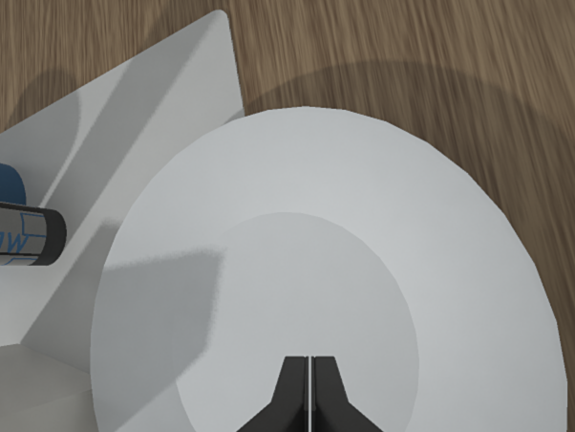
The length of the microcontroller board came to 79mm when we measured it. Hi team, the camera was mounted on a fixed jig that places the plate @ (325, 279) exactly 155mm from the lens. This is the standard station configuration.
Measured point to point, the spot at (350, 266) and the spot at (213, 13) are 158mm apart.
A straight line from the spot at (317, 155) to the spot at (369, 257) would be 48mm long.
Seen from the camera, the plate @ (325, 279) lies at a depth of 155mm.
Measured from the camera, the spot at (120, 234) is 197mm away.
